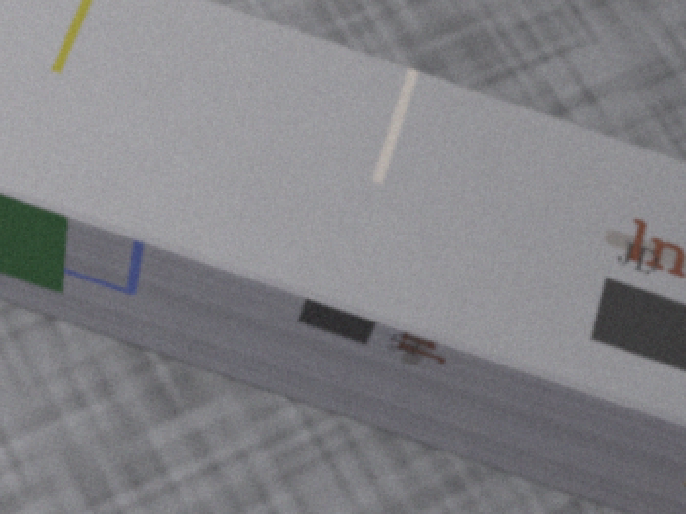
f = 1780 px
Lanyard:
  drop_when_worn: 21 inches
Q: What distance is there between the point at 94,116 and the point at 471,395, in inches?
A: 2.8 inches
